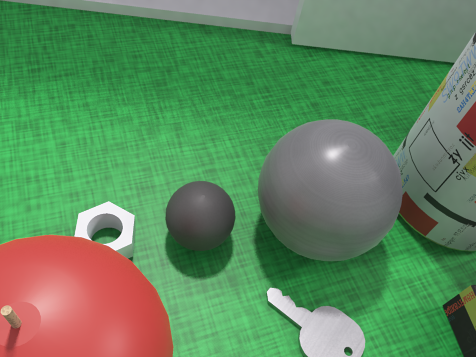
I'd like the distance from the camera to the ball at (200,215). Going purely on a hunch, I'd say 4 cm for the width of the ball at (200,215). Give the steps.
Real span ≈ 3.2 cm
Edges: (165, 215), (235, 215)
Span in pixels = 235 - 165 = 70 px
Focal length ≈ 450 px
Distance from the camera = focal length × real span / span in pixels = 450 × 3.2 / 70 = 20.6 cm
